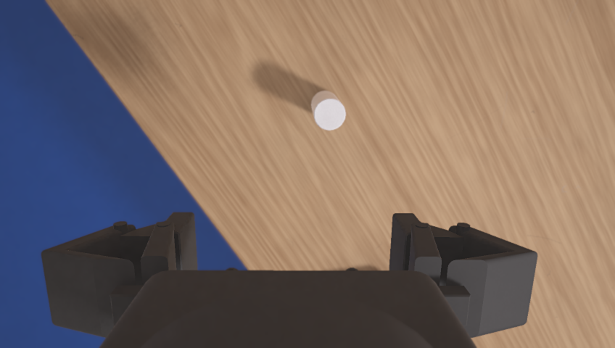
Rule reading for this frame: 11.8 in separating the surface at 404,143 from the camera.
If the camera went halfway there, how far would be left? 5.9 in
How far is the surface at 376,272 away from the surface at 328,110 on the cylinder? 5.9 in
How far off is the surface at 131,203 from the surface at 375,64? 39.7 in
